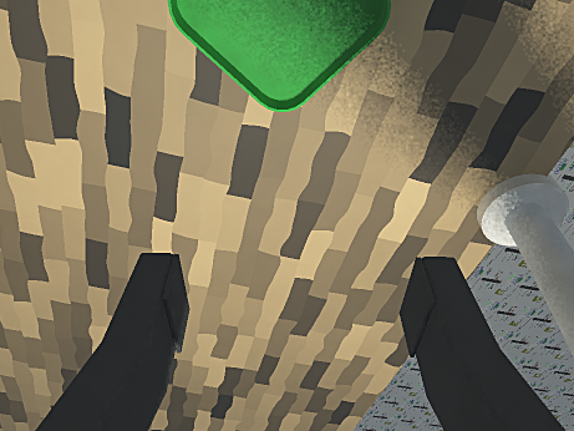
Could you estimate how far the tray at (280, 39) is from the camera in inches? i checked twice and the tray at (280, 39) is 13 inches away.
Measured from the camera, the tray at (280, 39) is 13 inches away.
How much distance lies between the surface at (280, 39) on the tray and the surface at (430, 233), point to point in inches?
The 3D distance between the surface at (280, 39) on the tray and the surface at (430, 233) comes to 9.7 inches.
